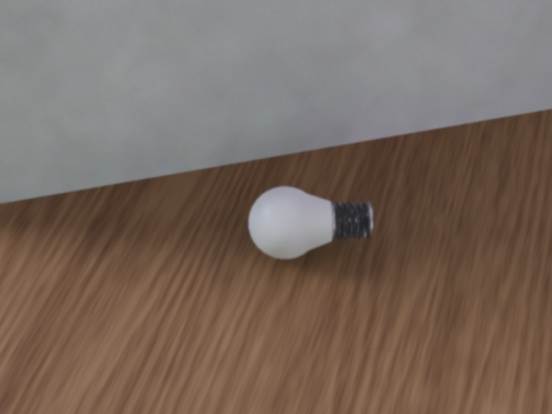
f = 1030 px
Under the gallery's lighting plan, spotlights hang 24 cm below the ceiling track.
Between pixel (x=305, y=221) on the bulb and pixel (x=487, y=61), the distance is 9 cm.
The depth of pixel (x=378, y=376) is 28 cm.
